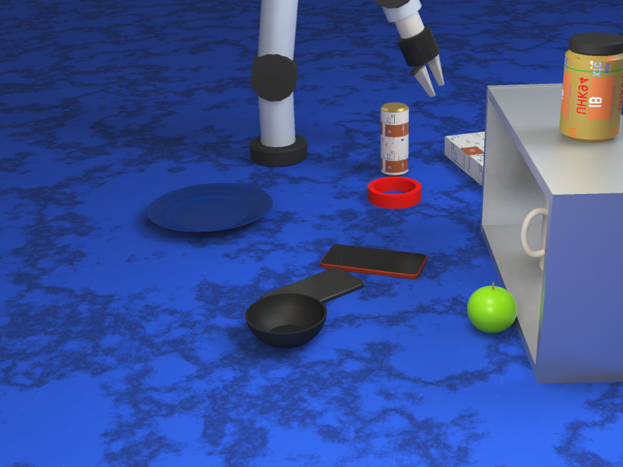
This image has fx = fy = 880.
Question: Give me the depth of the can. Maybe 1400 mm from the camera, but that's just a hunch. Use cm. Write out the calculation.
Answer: Real size ≈ 5.2 cm
Edge pixels: (381, 139), (408, 139)
Size in the image = 408 - 381 = 27 px
Depth = focal length × real size / size in the image = 880 × 5.2 / 27 = 169.5 cm
